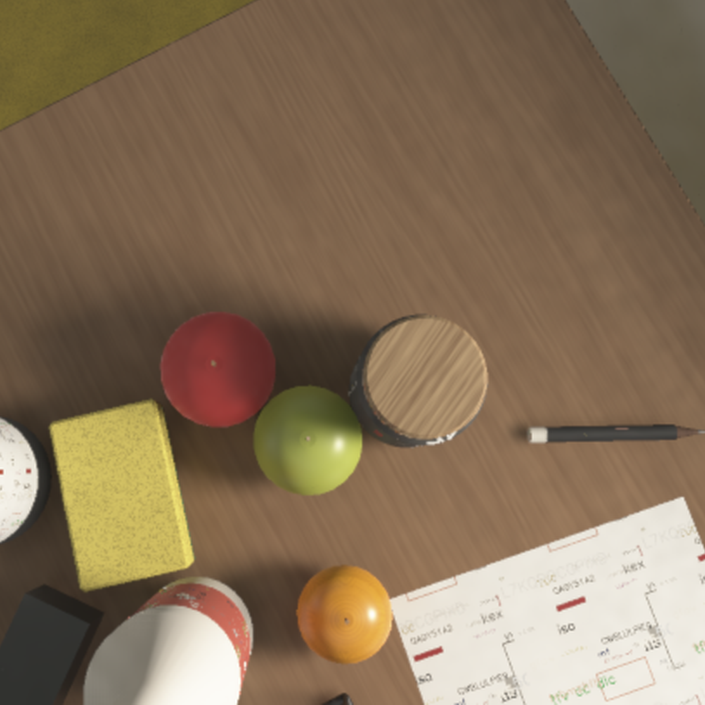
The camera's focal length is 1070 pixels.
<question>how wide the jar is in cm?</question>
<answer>7.9</answer>
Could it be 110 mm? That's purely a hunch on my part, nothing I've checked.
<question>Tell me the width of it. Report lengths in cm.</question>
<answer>7.9</answer>
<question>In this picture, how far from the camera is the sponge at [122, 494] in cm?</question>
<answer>69.3</answer>
